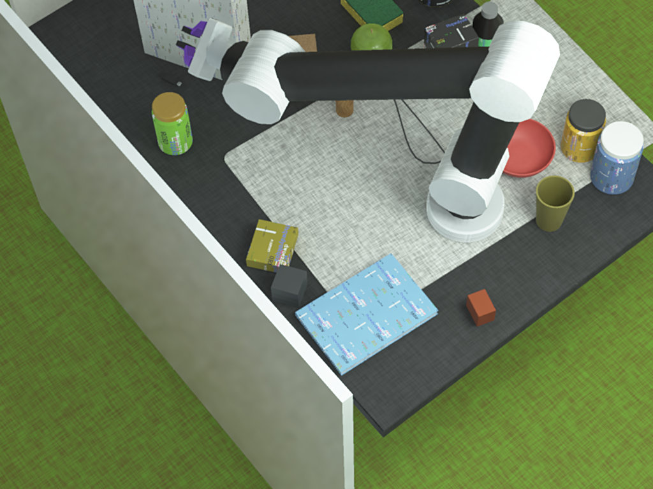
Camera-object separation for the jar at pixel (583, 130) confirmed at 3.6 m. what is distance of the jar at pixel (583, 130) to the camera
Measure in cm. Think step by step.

Distance from the camera = 360.0 cm (given)
No estimate is needed, so the answer is 360.0 cm.
